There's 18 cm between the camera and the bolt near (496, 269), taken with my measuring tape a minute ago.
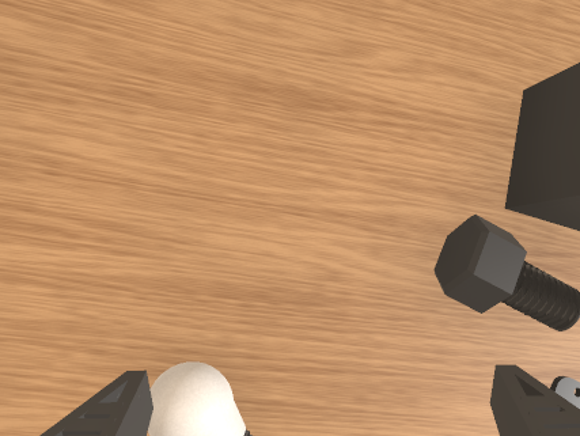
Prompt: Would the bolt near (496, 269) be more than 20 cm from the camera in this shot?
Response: nope

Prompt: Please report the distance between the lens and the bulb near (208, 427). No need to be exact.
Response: 16 cm

